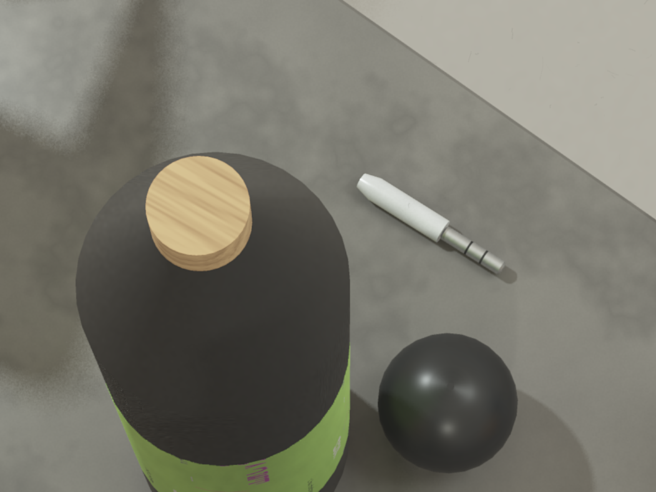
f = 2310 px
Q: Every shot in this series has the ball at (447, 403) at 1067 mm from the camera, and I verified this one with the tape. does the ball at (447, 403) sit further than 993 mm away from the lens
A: yes
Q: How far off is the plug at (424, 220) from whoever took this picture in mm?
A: about 1150 mm
